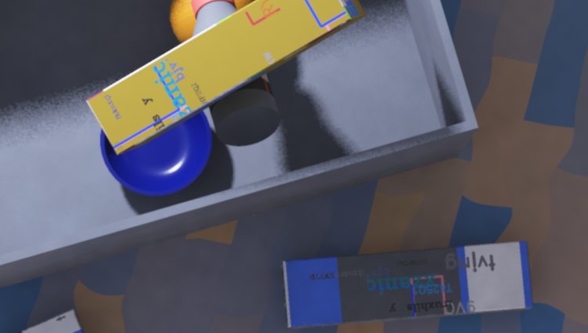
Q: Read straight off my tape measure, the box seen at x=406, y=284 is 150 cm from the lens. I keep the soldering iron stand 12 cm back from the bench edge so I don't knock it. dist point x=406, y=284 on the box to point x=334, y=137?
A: 12 cm
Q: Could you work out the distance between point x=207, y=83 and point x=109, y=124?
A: Straight line: 7 cm.
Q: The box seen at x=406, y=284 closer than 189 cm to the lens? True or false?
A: True
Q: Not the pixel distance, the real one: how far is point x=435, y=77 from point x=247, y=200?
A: 16 cm
